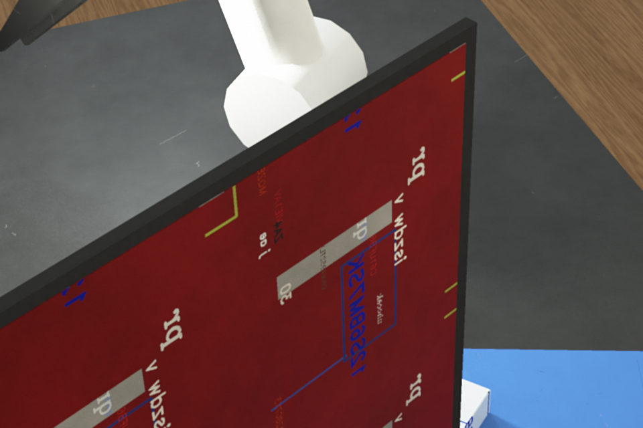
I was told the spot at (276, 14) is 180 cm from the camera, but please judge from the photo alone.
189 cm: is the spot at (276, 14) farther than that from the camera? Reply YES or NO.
NO

